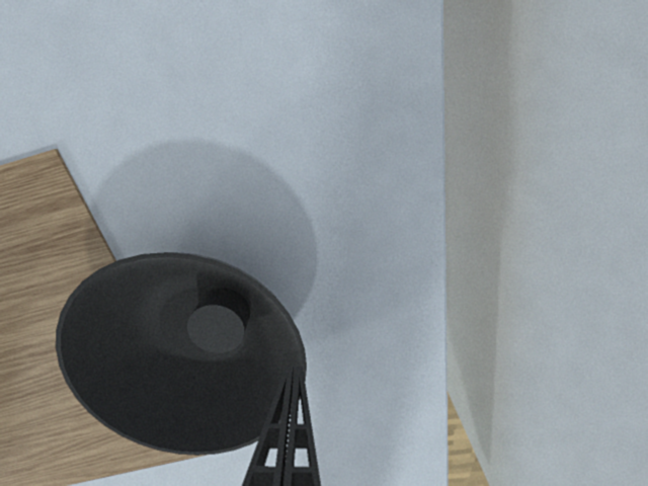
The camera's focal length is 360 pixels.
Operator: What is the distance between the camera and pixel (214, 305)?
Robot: 0.227 meters
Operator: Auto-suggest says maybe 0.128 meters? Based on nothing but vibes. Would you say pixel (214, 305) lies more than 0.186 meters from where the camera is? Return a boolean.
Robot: true
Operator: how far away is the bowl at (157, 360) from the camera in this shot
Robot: 0.266 meters
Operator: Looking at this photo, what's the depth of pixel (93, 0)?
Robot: 0.194 meters
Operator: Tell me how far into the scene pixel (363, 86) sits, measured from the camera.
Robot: 0.211 meters
